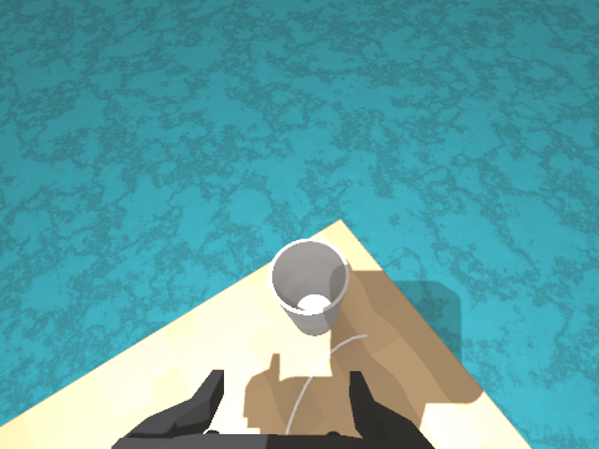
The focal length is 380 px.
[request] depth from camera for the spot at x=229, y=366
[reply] around 0.399 metres
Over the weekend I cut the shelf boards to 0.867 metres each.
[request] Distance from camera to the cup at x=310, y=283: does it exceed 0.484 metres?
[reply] no
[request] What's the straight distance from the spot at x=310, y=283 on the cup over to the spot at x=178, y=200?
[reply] around 1.116 metres
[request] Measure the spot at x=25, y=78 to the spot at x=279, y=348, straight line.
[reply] around 2.097 metres
